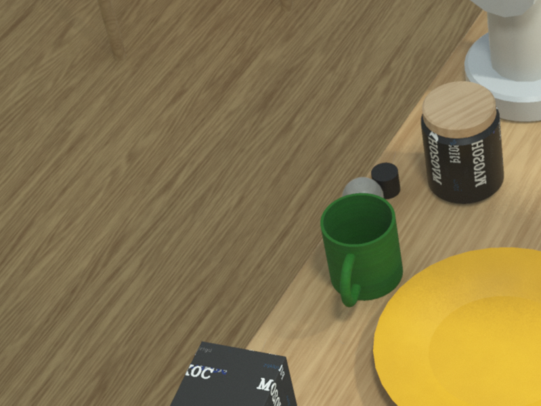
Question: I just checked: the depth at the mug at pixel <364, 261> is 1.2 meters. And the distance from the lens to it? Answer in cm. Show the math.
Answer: Distance from the camera ≈ 120.0 cm (from the question)
Answer: 120.0 cm
